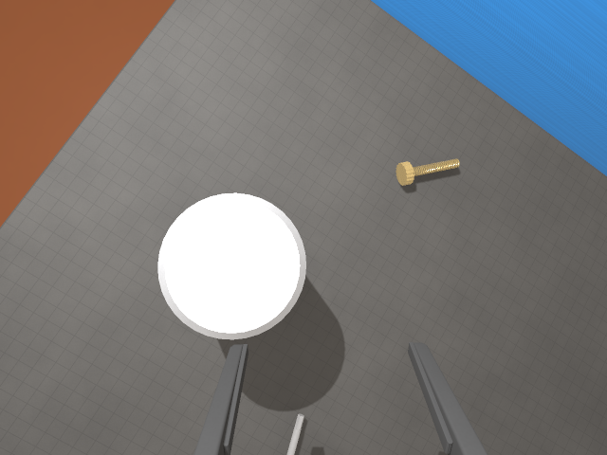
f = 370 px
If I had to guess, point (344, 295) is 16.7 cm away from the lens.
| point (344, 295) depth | 30.4 cm. |
